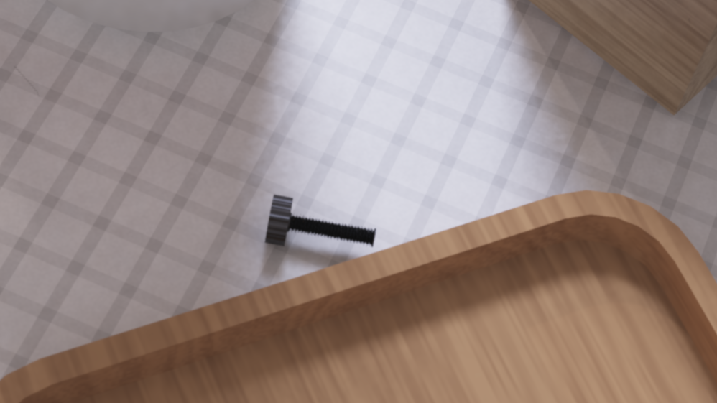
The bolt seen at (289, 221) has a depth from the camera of 349 millimeters.
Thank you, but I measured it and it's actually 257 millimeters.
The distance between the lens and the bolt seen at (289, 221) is 257 millimeters.
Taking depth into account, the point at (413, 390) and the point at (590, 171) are 49 millimeters apart.
